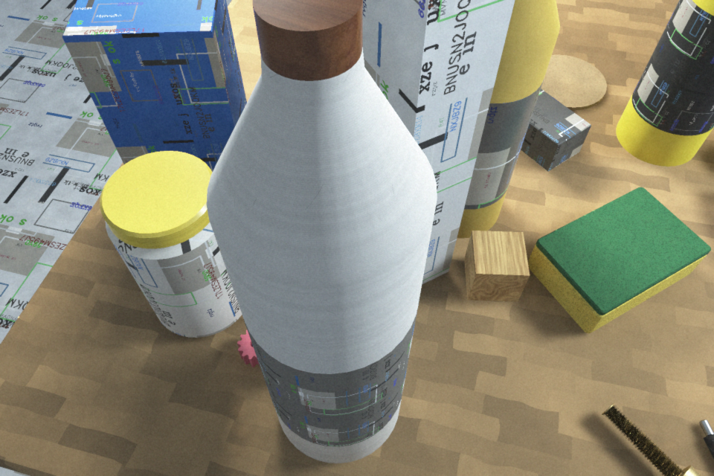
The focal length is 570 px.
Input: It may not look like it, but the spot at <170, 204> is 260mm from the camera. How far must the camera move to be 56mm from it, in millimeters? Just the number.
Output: 204
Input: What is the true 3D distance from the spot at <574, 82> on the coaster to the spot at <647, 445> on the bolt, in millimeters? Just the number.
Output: 289
